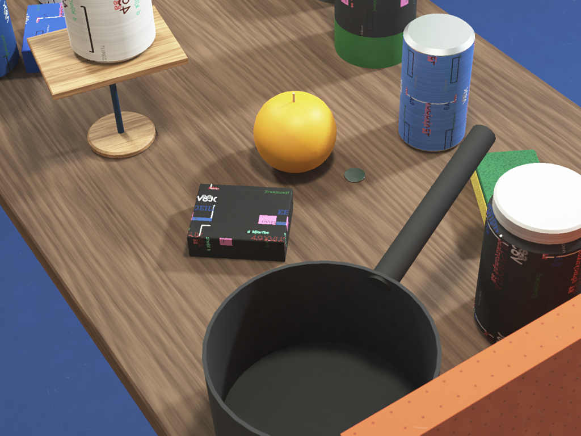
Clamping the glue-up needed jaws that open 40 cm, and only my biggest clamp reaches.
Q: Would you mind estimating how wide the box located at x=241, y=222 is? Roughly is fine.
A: About 9 cm.
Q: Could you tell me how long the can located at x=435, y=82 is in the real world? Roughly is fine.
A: About 13 cm.
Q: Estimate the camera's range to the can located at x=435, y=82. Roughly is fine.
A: About 99 cm.
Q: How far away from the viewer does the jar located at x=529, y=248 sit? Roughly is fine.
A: About 79 cm.
